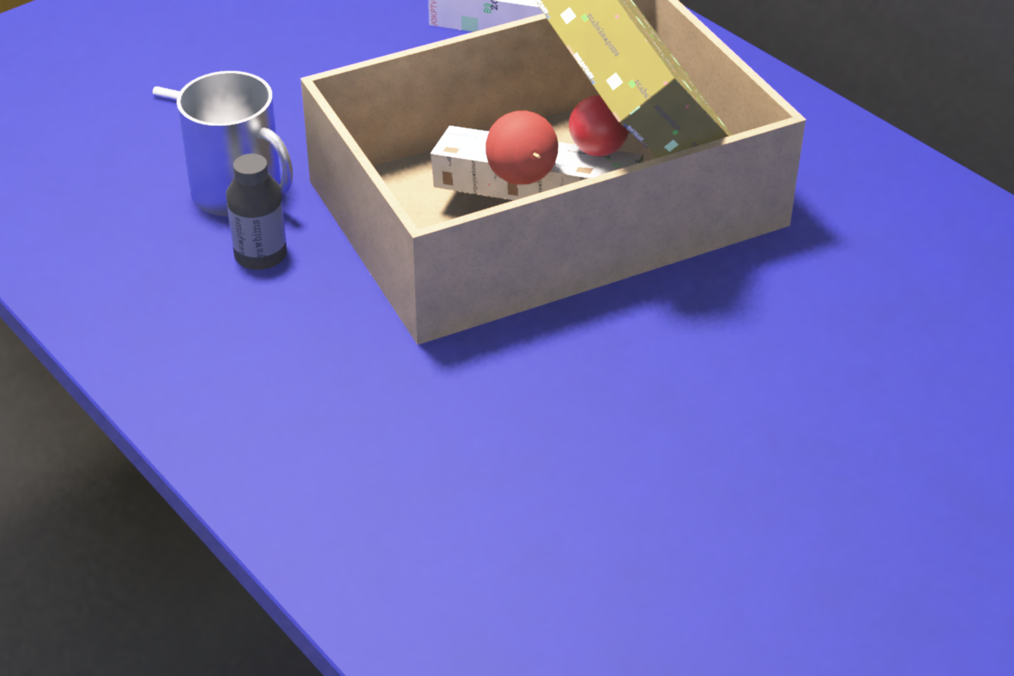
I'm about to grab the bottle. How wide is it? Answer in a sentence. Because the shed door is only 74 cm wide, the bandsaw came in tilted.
The bottle measures 5 cm across.
